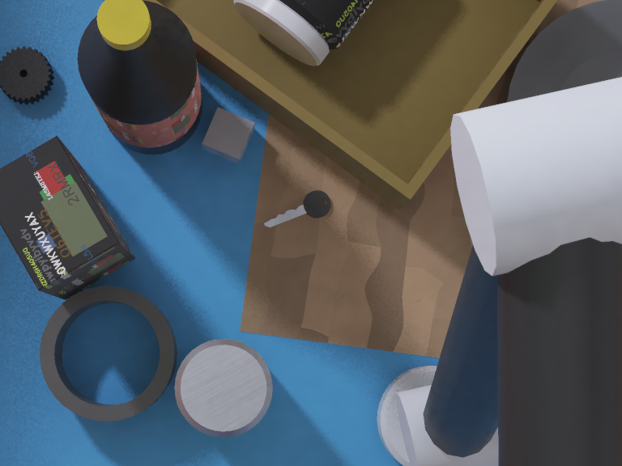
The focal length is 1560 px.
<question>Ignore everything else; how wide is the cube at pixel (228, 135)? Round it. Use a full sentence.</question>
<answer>The width of the cube at pixel (228, 135) is 0.03 m.</answer>
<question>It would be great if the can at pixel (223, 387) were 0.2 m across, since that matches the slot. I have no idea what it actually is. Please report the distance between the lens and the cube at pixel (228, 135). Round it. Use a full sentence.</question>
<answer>In camera coordinates, the cube at pixel (228, 135) has a depth of 1.15 m.</answer>
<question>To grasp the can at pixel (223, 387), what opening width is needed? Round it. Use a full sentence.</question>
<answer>The width across the can at pixel (223, 387) works out to 0.07 m.</answer>
